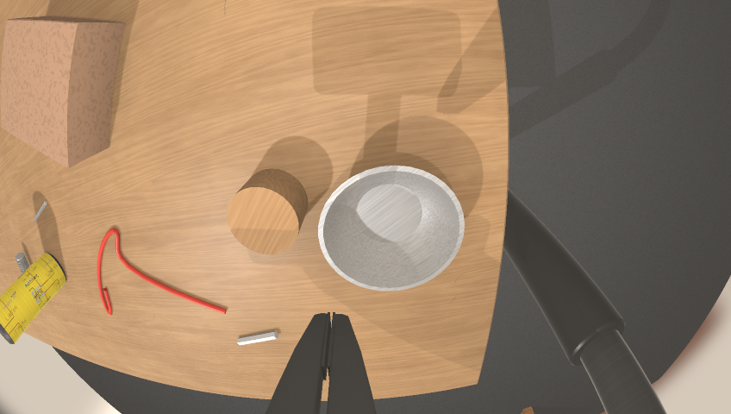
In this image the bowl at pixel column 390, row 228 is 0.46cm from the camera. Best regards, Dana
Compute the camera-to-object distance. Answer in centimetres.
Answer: It looks closer to 19.5cm, so I'd double-check that 0.46cm.
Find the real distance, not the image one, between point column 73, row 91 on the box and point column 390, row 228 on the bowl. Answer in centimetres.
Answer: 23.7cm.
